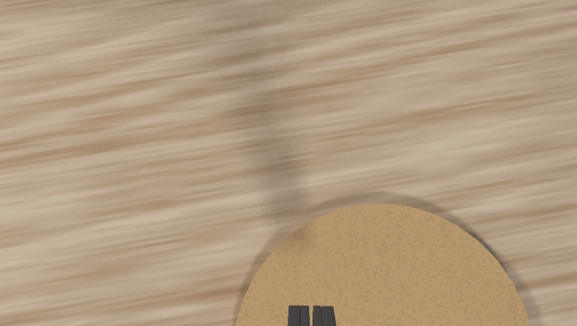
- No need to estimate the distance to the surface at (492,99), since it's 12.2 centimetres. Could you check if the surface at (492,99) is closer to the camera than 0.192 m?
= Yes
